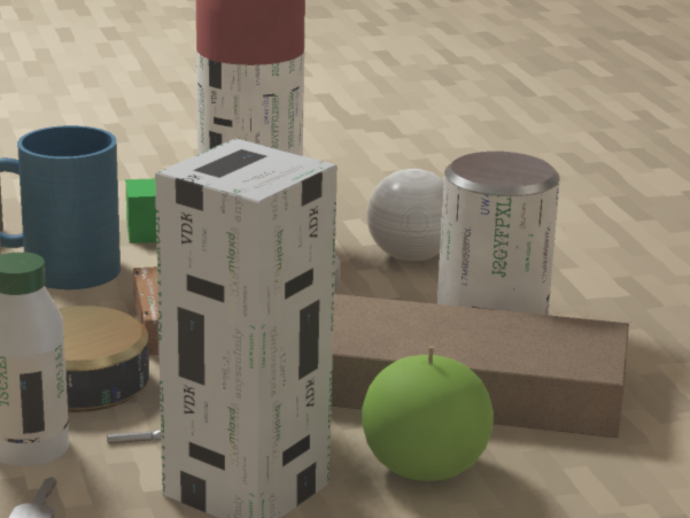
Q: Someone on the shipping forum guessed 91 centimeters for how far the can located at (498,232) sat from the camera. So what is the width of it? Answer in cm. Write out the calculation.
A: Depth ≈ 110.6 cm
Edges: (441, 225), (555, 235)
Apparent size = √((555 − 441)² + (235 − 225)²) = 114 px
Focal length ≈ 1720 px
Real size = depth × apparent size ÷ focal length = 110.6 × 114 ÷ 1720 = 7.3 cm
